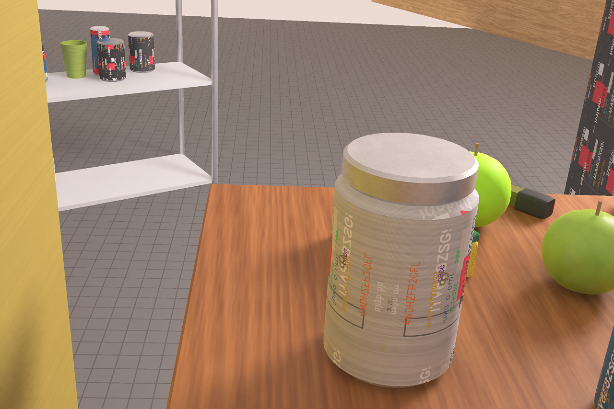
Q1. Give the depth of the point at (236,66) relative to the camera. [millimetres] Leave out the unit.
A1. 3600

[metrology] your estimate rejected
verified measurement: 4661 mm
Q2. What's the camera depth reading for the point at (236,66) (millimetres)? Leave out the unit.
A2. 4661

